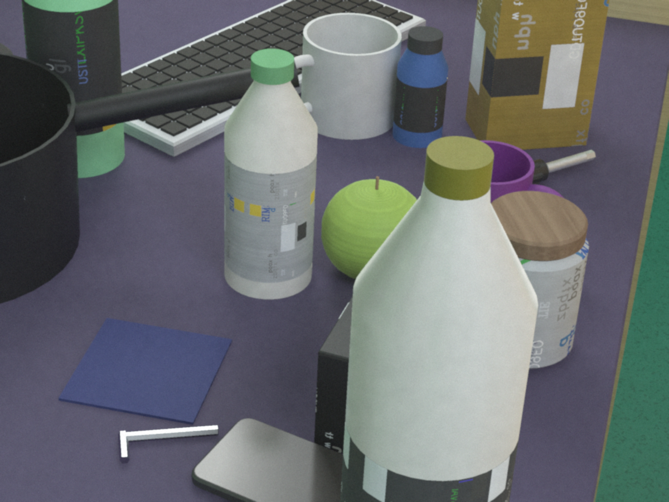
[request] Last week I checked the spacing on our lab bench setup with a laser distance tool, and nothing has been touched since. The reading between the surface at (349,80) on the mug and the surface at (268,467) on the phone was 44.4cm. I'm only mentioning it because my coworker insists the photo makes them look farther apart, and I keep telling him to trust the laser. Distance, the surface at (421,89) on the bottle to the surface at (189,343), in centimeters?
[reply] ~34.7 cm
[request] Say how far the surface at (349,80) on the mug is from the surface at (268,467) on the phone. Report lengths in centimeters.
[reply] 44.4 cm
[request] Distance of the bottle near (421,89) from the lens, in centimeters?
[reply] ~124.7 cm
